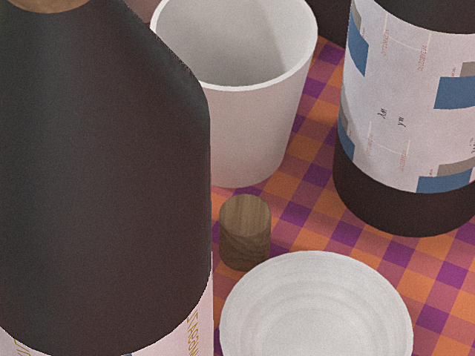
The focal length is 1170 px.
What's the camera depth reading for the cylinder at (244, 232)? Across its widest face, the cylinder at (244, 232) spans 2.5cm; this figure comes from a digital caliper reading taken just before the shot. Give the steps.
Real size ≈ 2.5 cm (from the question)
Edges: (219, 232), (270, 232)
Size in pixels = 270 - 219 = 51 px
Distance from the camera = focal length × real size / size in pixels = 1170 × 2.5 / 51 = 57.4 cm
